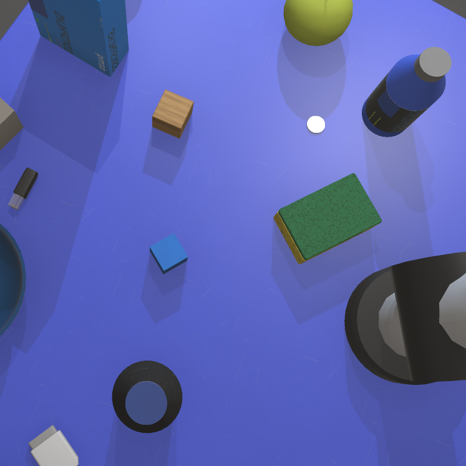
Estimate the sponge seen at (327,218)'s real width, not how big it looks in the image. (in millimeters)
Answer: 60mm
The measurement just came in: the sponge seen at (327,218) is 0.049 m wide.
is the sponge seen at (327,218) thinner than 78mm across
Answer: Yes.
